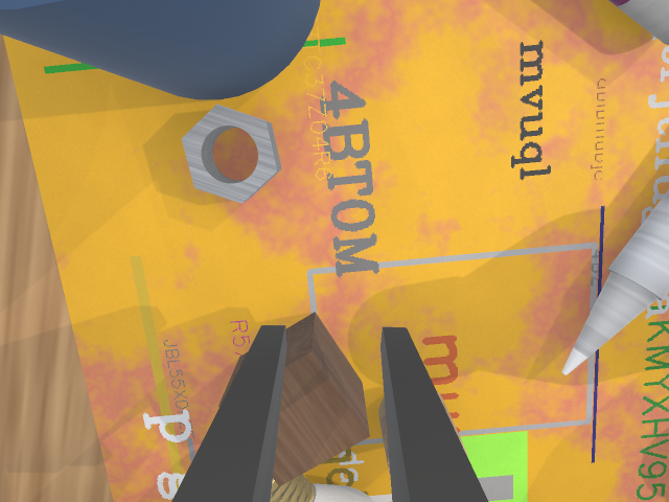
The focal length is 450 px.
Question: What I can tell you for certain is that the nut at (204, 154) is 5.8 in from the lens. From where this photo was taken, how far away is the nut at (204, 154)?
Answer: 5.8 in.

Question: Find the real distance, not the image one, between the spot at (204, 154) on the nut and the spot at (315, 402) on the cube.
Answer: About 3.4 in.

